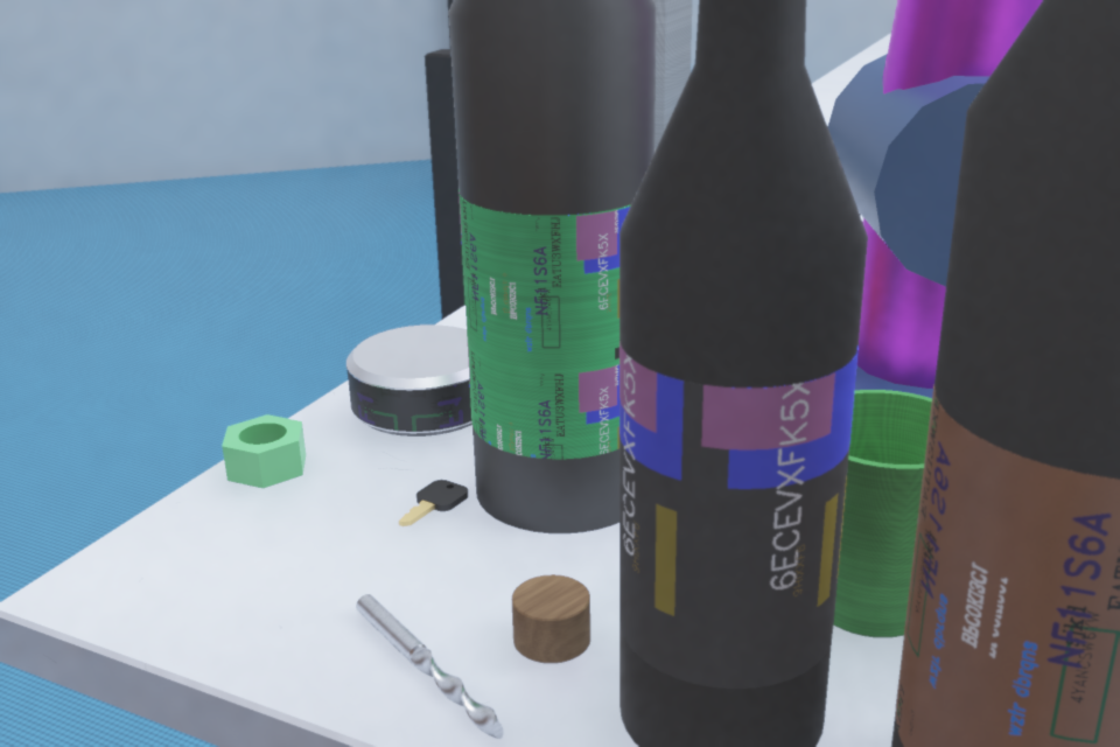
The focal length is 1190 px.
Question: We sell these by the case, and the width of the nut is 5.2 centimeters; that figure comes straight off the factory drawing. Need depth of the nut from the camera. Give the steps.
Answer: Real size ≈ 5.2 cm (given)
Edge pixels: (225, 457), (304, 445)
Size in pixels = √((304 − 225)² + (457 − 445)²) = 80 px
Depth = focal length × real size ÷ size in pixels = 1190 × 5.2 ÷ 80 = 77.3 cm
